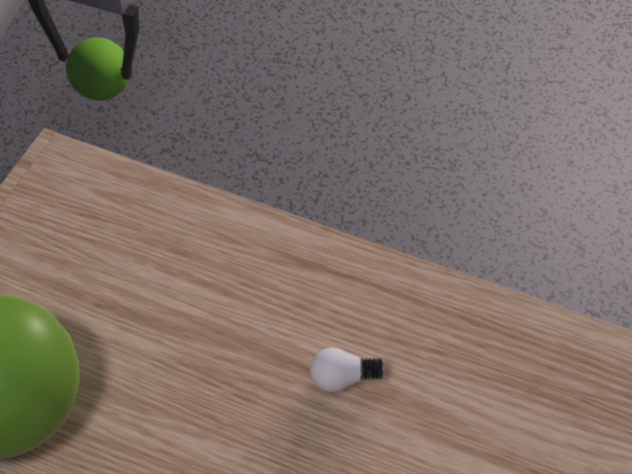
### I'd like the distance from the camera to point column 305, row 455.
59 centimetres

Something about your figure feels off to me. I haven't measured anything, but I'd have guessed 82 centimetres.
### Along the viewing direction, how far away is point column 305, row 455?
59 centimetres

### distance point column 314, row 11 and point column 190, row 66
21.1 centimetres

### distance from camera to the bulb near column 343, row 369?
59.7 centimetres

